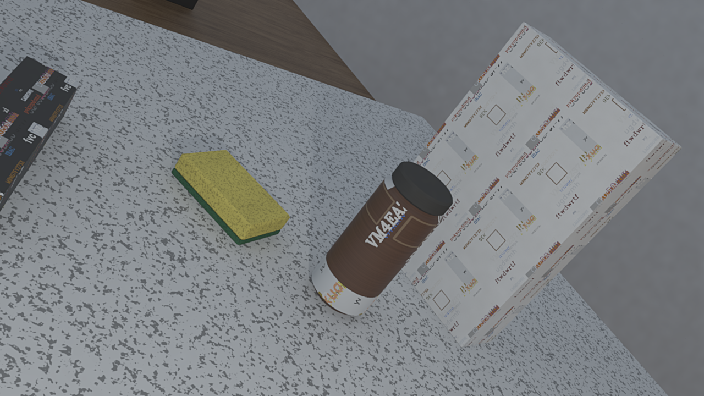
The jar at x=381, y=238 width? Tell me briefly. Approximately 5.9 centimeters.
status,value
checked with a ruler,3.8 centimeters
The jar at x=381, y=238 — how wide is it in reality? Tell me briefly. I'll go with the given 3.8 centimeters.
